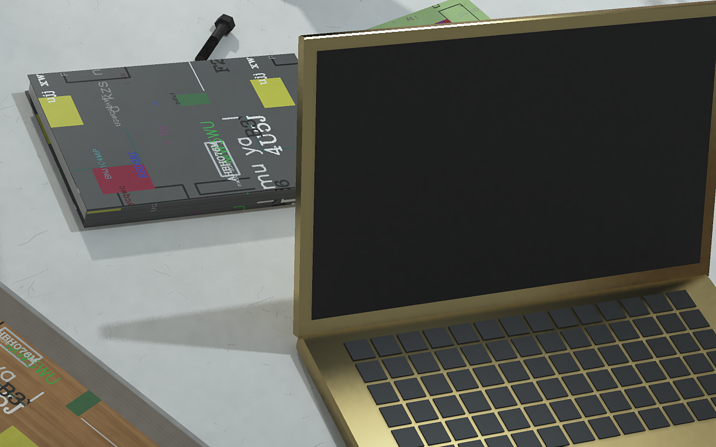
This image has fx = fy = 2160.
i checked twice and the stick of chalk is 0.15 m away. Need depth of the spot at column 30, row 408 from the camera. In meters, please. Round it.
2.1
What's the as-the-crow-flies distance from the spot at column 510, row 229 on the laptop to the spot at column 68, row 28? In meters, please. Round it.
0.4
